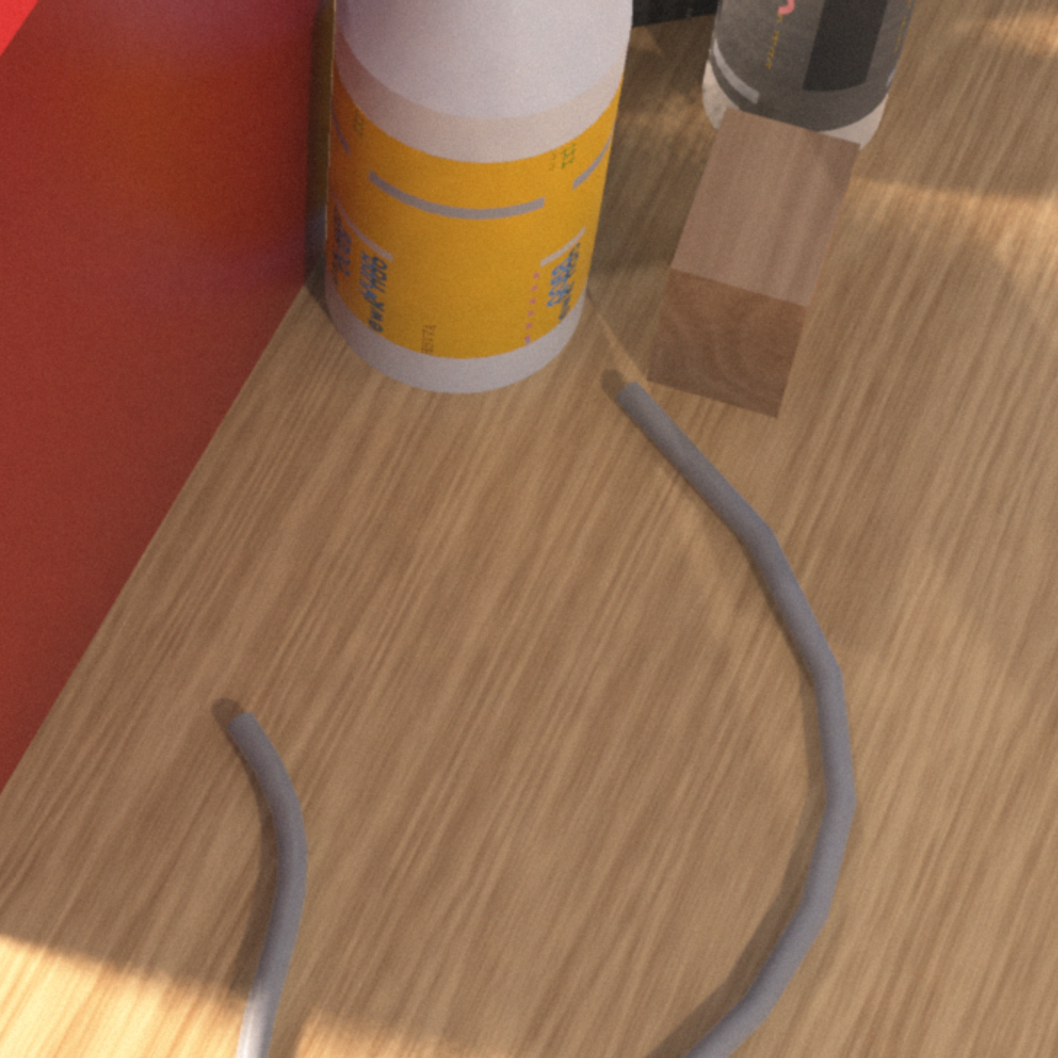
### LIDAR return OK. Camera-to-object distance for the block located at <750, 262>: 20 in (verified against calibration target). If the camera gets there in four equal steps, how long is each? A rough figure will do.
5 in

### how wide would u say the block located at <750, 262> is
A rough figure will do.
1 in

